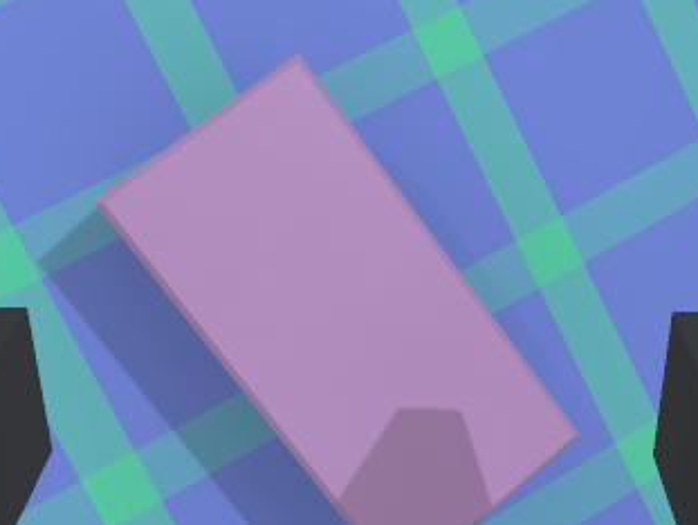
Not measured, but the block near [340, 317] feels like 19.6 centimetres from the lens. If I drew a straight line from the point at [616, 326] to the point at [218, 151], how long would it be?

That's roughly 8.8 centimetres.

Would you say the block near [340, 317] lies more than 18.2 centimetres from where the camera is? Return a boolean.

False

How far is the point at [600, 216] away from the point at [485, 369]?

approx 4.9 centimetres

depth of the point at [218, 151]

I'd estimate 15 centimetres.

